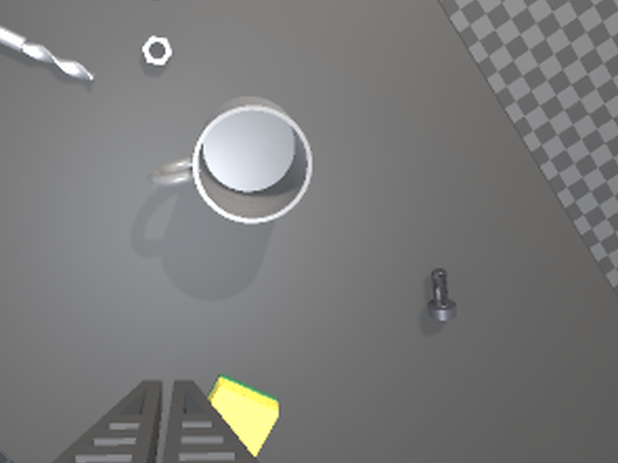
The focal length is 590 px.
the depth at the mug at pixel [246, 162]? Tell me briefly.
I'd say 0.462 m.
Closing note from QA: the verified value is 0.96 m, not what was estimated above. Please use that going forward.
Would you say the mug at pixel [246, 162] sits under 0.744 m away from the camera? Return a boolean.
false
